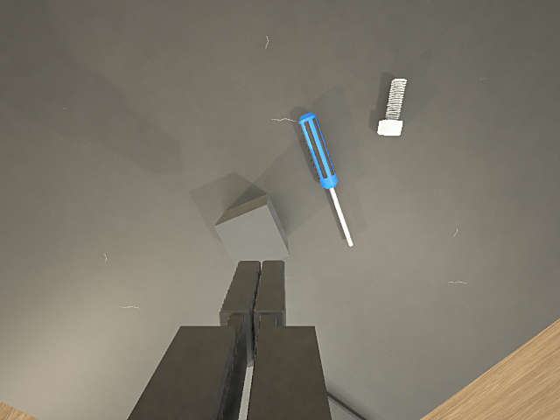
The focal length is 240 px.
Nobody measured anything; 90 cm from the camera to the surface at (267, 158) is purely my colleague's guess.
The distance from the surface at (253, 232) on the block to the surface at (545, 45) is 25.7 cm.
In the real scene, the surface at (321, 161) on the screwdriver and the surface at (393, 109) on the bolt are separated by 6.4 cm, point to point.
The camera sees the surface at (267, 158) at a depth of 19.3 cm.
